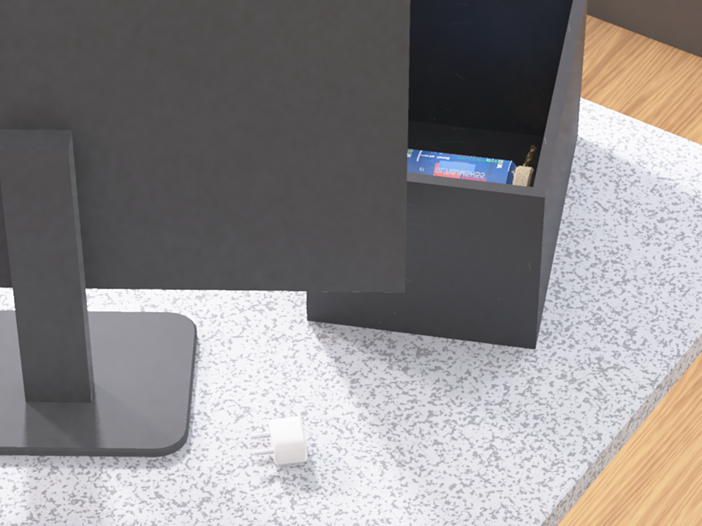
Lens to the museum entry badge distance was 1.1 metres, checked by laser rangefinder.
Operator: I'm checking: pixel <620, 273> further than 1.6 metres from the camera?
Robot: Yes.
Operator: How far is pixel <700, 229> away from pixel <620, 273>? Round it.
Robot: 0.1 metres.
